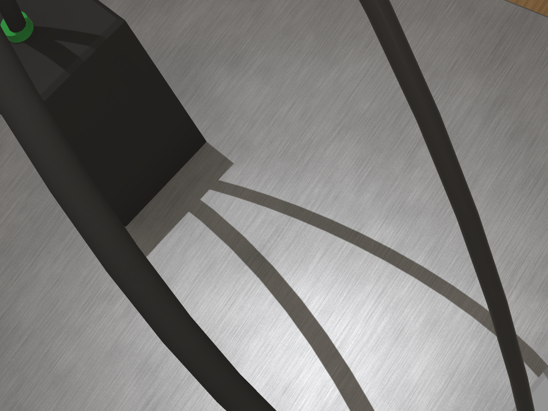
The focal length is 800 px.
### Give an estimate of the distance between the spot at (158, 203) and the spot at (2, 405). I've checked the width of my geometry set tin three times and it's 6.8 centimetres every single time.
12.7 centimetres

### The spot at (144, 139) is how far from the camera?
38.6 centimetres

